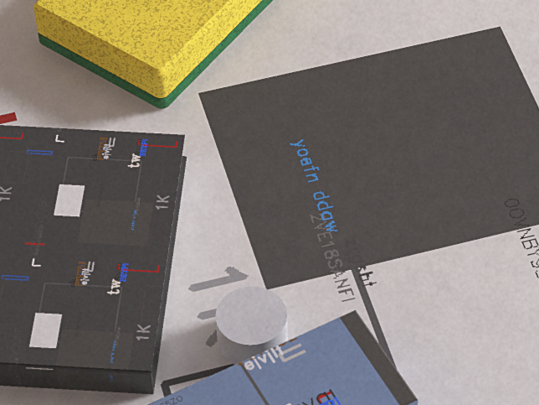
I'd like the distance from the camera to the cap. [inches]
Roughly 31.5 in.

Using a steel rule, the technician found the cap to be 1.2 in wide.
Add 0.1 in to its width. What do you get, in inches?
It works out to 1.3 in.

